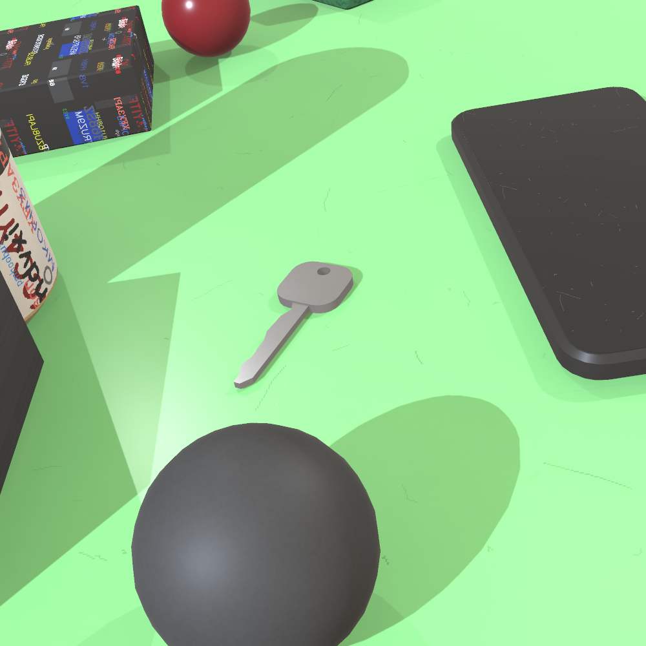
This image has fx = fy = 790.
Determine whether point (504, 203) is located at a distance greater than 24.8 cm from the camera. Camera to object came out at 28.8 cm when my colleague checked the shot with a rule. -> Yes
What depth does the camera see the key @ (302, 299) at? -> About 27 cm
